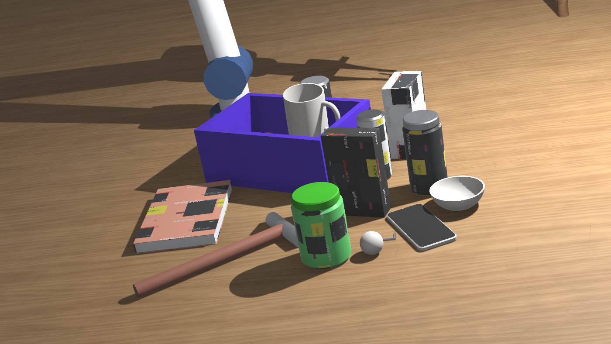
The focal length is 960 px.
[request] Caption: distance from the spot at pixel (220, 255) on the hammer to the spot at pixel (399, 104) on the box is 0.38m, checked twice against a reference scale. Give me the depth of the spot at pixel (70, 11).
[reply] About 2.81m.
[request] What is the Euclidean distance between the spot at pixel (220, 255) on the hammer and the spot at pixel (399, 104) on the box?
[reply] 0.38m.
